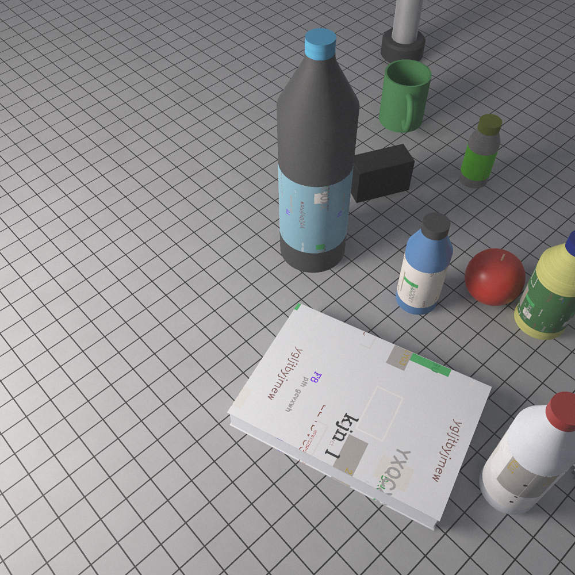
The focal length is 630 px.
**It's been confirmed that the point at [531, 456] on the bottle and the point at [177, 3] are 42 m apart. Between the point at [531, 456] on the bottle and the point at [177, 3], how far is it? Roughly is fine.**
That 42 m doesn't fit this picture. I'd estimate 42 inches.

